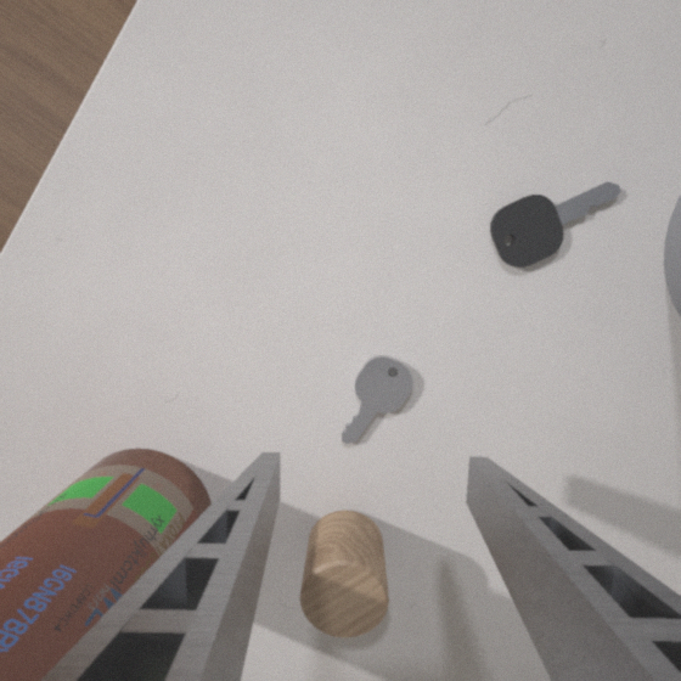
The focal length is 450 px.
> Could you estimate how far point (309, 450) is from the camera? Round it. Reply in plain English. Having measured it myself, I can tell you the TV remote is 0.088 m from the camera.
It's about 0.18 m away.
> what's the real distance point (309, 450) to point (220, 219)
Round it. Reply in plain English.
Around 0.1 m, point to point.
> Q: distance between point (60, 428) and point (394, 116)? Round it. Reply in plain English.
Roughly 0.18 m in a straight line.
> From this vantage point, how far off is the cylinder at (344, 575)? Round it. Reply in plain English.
It's 0.16 m away.
